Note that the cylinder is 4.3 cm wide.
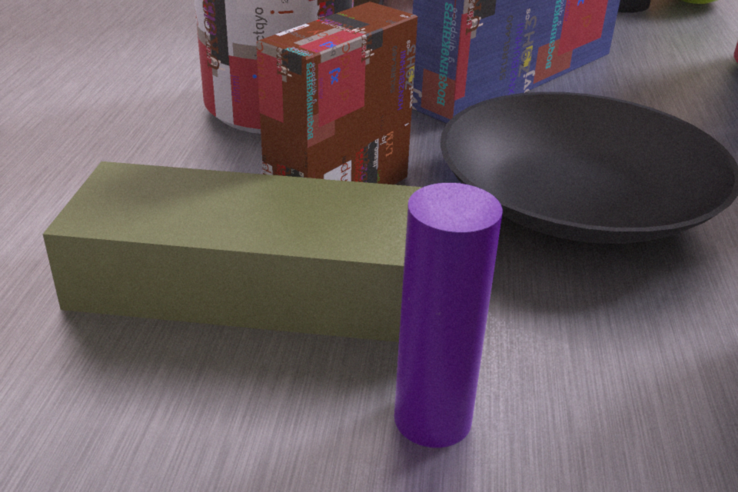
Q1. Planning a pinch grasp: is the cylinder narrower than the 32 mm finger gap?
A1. No

